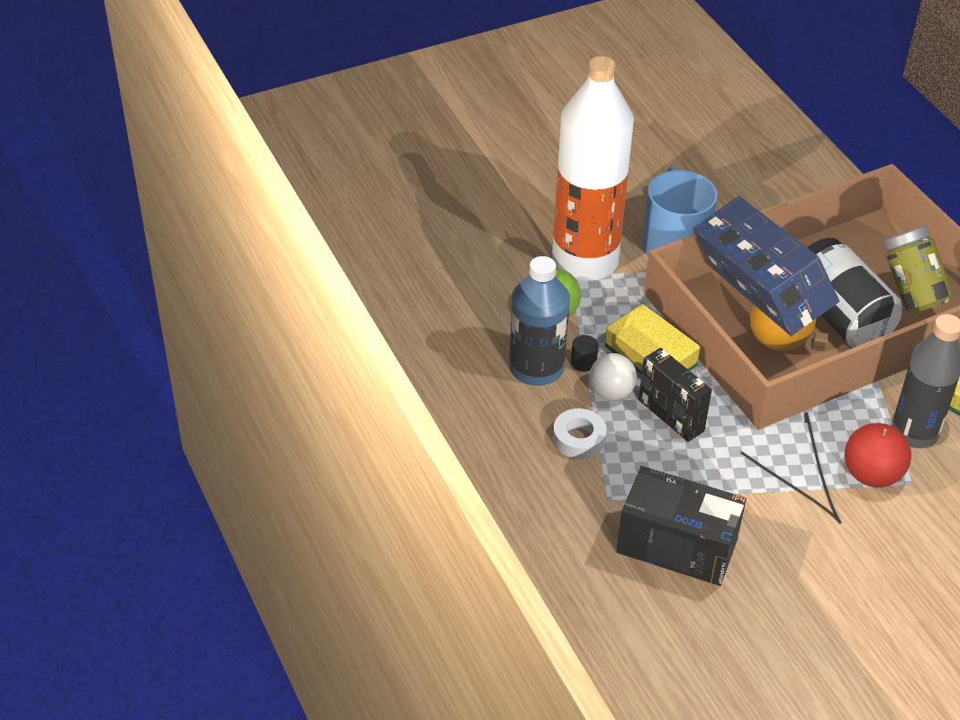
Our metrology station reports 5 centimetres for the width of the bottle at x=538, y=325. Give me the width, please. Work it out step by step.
Physical size: about 5.0 cm (given)
No estimate is needed, so the answer is 5.0 cm.
